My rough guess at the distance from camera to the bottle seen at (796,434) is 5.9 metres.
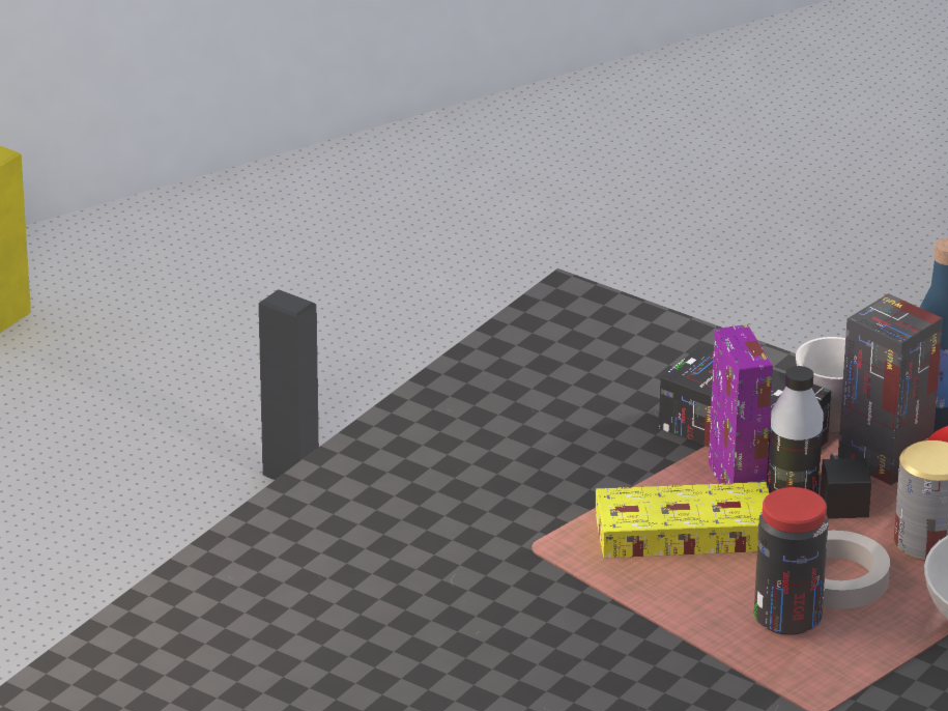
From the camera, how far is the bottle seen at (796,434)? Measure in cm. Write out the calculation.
True span ≈ 5.4 cm
Edges: (771, 428), (822, 431)
Span in pixels = √((822 − 771)² + (431 − 428)²) = 51 px
Focal length ≈ 4080 px
Distance = focal length × true span ÷ span in pixels = 4080 × 5.4 ÷ 51 = 432.0 cm
